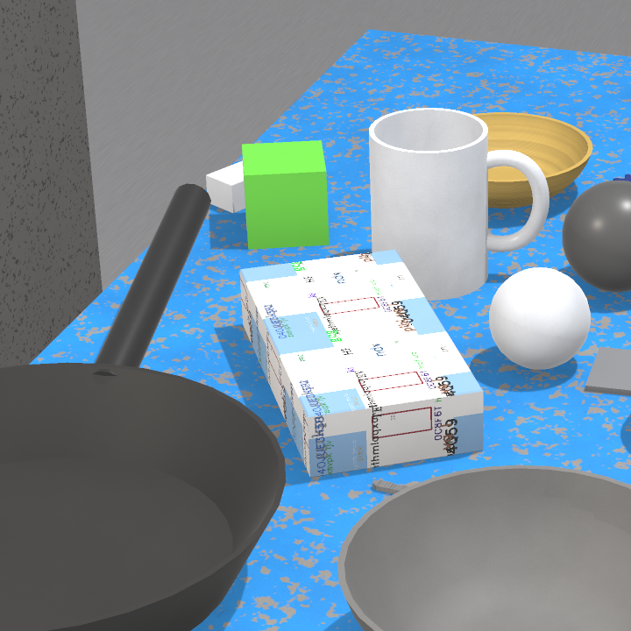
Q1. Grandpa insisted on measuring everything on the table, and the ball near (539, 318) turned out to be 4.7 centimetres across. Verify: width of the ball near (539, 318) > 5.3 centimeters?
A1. no

